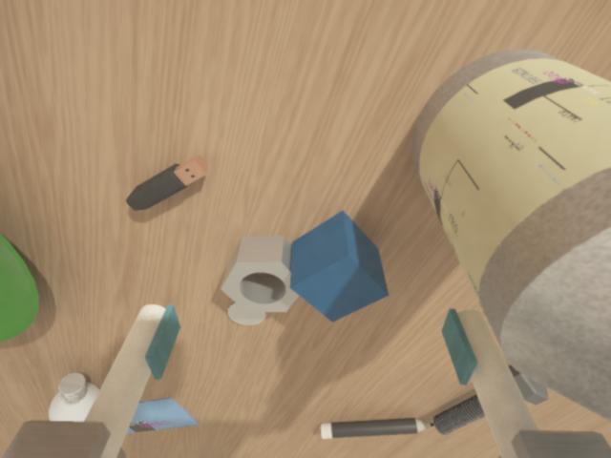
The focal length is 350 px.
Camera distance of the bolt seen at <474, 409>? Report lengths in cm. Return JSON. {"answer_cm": 27.4}
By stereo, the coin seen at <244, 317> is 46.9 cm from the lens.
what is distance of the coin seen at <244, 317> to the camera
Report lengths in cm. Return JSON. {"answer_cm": 46.9}
